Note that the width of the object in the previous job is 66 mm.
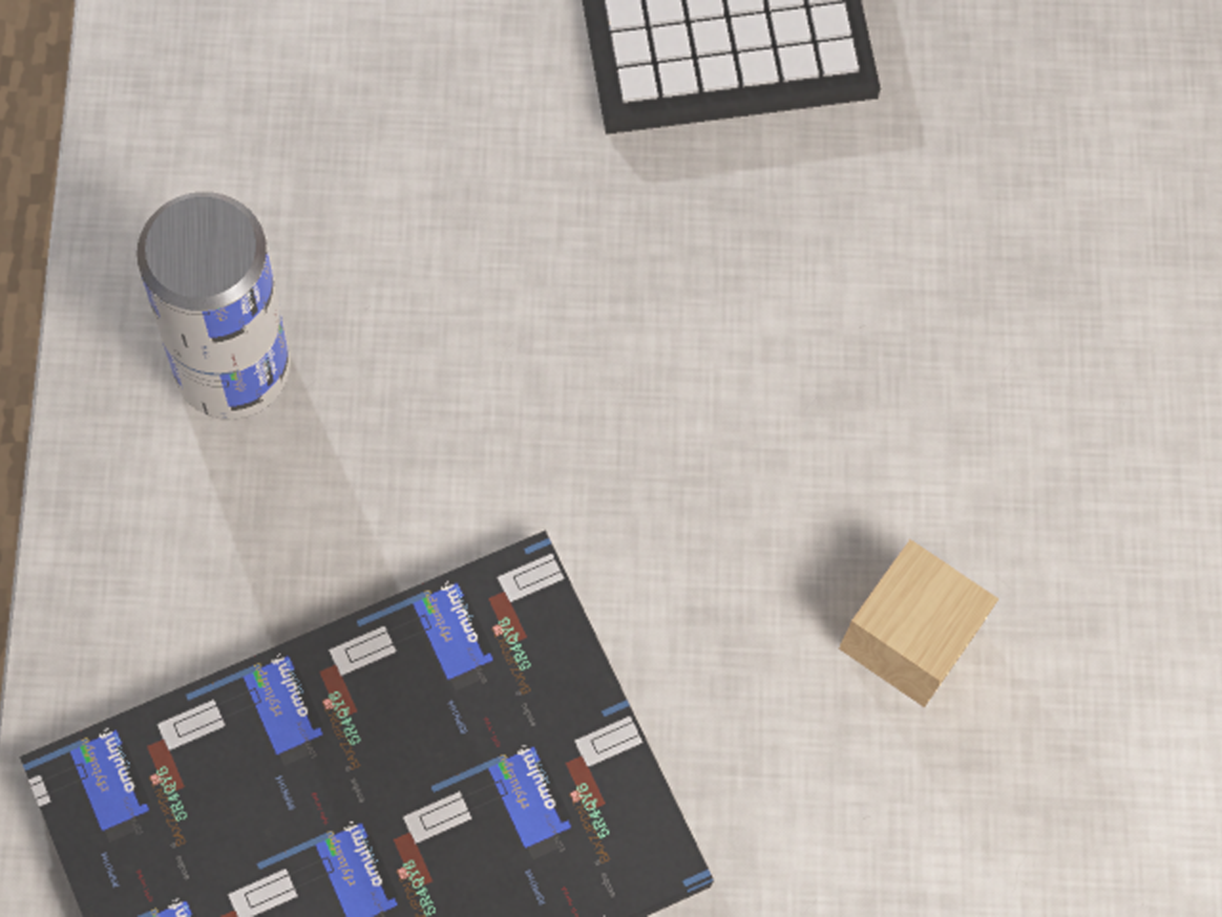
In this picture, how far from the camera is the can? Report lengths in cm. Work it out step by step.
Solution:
Actual span: about 5.1 cm
Edge pixels: (156, 324), (273, 287)
Span in pixels = sqrt((273 - 156)^2 + (324 - 287)^2) = 123 px
Focal length: about 2560 px
Distance from the camera = focal length * actual span / span in pixels = 2560 * 5.1 / 123 = 106.1 cm
